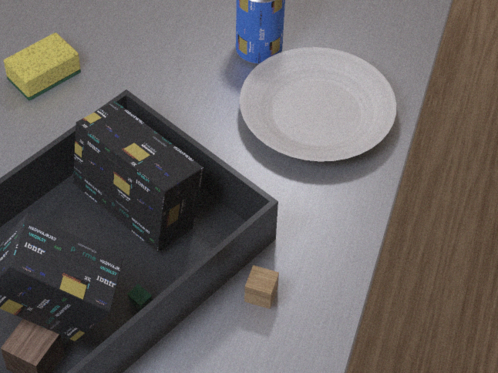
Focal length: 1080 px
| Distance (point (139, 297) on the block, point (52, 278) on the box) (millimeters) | 157 |
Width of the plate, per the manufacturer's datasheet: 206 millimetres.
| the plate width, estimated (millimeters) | 206 |
